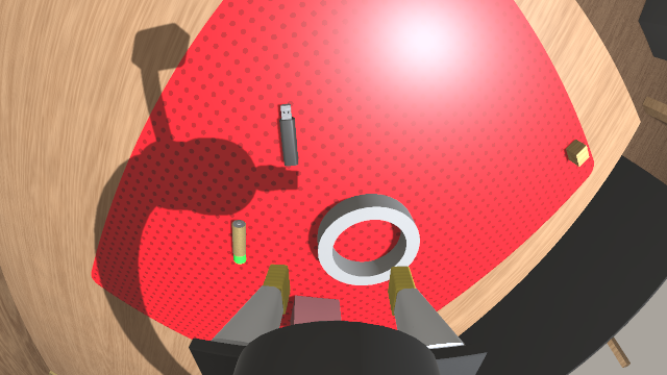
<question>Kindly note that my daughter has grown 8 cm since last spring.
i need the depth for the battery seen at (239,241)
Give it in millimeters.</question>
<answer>289 millimeters</answer>
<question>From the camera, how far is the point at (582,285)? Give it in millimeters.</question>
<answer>437 millimeters</answer>
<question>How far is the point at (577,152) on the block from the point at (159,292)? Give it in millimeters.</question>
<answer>560 millimeters</answer>
